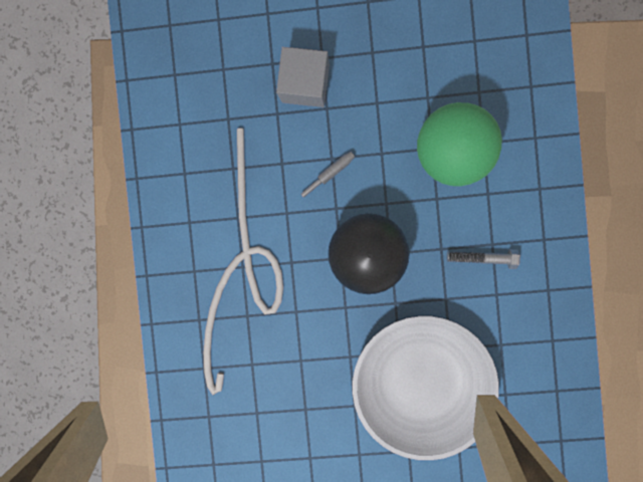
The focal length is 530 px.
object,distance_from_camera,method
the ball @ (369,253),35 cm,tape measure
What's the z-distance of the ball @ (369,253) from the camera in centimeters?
35

